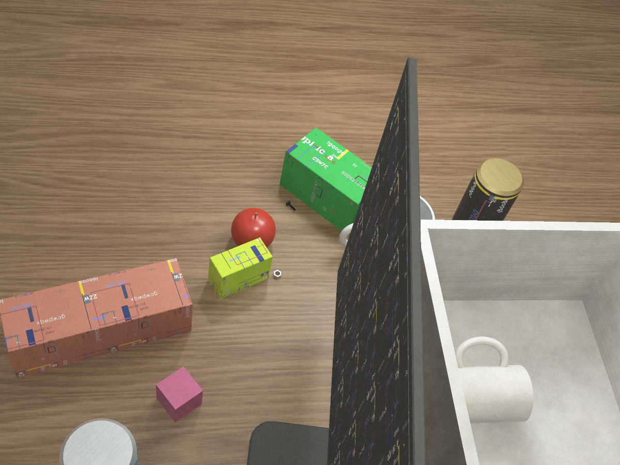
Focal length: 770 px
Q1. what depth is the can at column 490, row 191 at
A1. roughly 102.6 cm

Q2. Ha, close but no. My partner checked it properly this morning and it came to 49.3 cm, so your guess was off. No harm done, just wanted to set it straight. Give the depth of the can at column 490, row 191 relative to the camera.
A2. 49.3 cm

